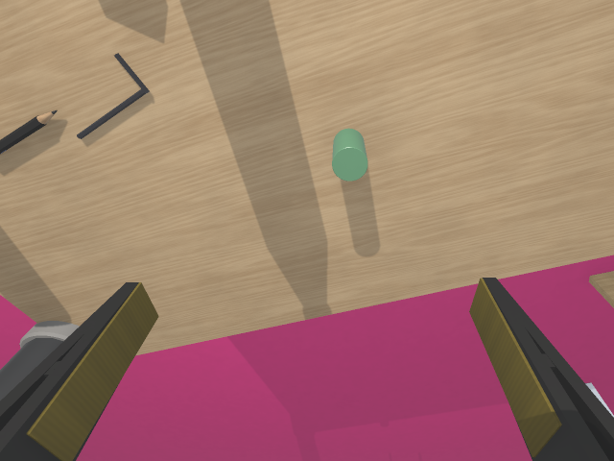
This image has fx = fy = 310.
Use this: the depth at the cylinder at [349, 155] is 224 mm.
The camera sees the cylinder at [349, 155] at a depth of 224 mm.
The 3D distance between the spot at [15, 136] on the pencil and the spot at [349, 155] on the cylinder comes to 275 mm.
